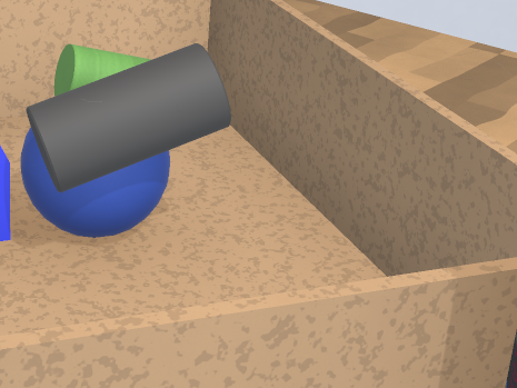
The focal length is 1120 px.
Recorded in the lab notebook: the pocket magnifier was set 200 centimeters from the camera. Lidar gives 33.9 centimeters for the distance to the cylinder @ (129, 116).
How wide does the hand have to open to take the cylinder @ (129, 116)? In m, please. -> 0.028 metres
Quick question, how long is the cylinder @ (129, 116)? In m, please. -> 0.059 metres
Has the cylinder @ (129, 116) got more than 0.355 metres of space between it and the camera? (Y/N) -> N
